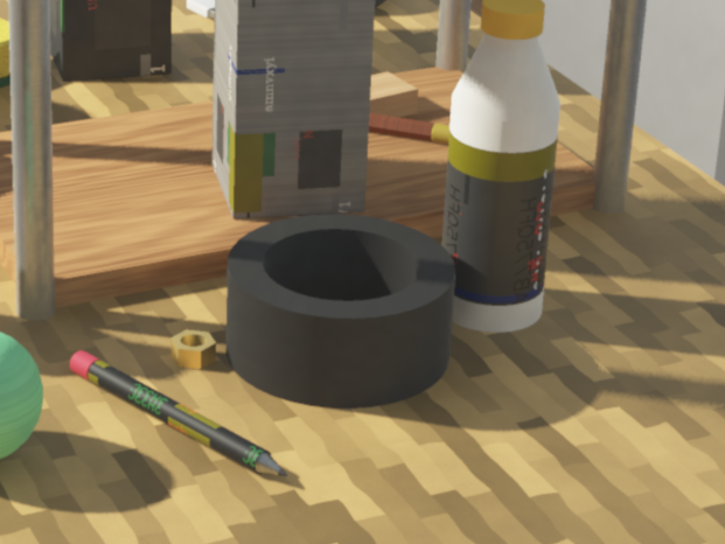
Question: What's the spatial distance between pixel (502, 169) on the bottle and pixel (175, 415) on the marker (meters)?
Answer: 0.201

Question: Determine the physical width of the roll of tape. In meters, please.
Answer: 0.107

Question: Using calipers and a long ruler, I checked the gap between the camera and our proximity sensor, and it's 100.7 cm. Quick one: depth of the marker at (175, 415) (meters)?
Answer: 0.995

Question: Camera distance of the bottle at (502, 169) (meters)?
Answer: 1.056

